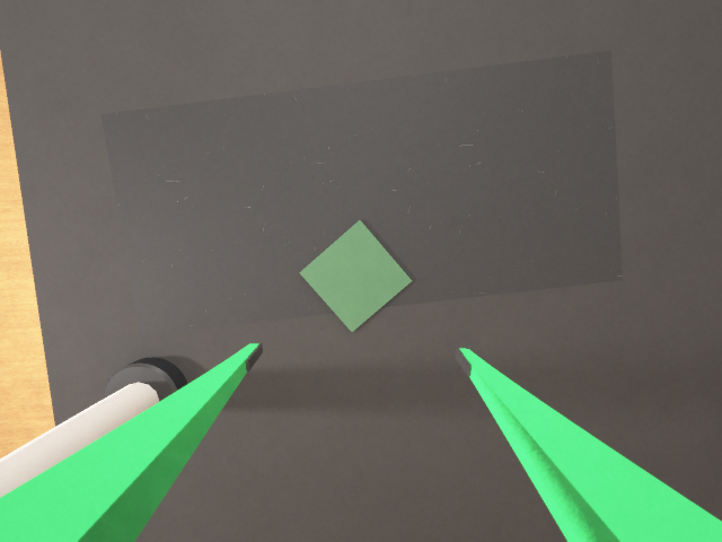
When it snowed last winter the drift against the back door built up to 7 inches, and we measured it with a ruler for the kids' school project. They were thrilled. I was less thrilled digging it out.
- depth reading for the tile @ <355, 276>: 12 inches
